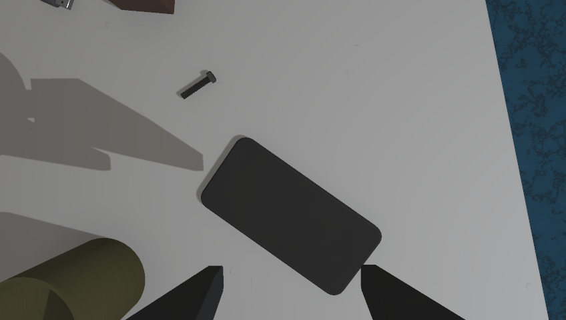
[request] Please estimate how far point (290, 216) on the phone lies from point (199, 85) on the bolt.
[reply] 0.14 metres.
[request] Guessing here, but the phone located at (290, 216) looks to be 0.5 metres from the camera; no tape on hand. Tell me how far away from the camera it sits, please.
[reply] 0.26 metres.
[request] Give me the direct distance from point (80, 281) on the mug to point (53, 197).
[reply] 0.111 metres.
